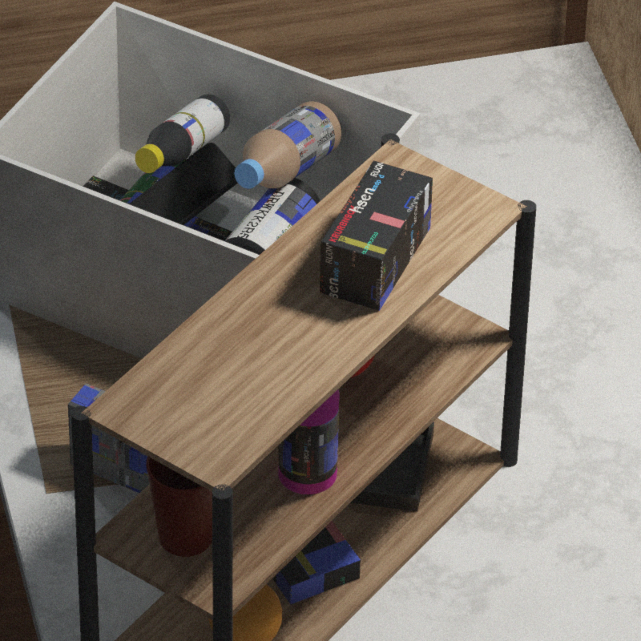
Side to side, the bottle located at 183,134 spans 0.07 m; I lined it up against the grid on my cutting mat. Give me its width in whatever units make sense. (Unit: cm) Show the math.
Real span = 7.0 cm (given)
So the width is 7.0 cm.
